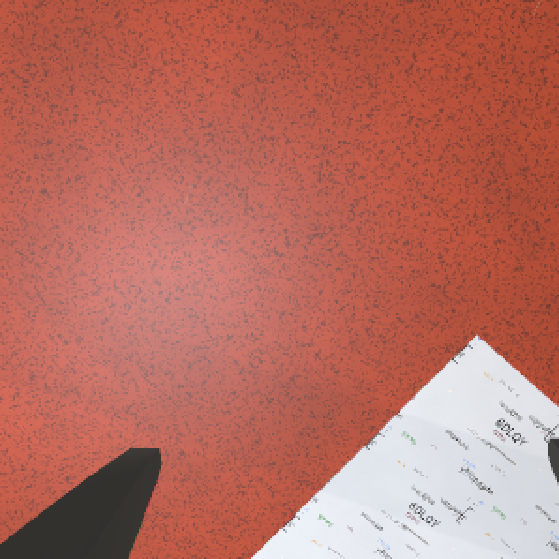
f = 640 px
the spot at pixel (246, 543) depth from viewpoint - 357 millimeters
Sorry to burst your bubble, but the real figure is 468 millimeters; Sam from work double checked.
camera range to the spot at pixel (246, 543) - 468 millimeters
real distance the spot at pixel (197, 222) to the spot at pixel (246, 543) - 229 millimeters
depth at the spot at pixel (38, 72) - 390 millimeters
